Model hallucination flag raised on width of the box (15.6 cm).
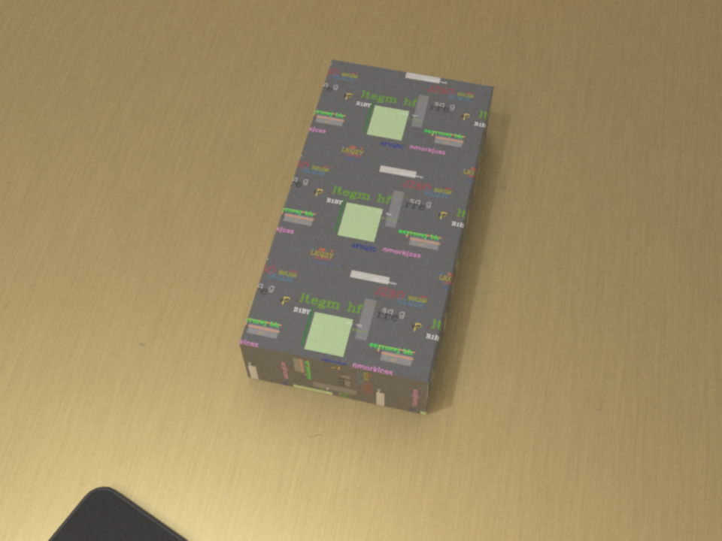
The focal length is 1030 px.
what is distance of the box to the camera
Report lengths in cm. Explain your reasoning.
Actual size ≈ 8.9 cm
Endpoints: (282, 212), (461, 251)
Size in the image = √((461 - 282)² + (251 - 212)²) = 183 px
Distance from the camera = focal length · actual size / size in the image = 1030 · 8.9 / 183 = 50.1 cm
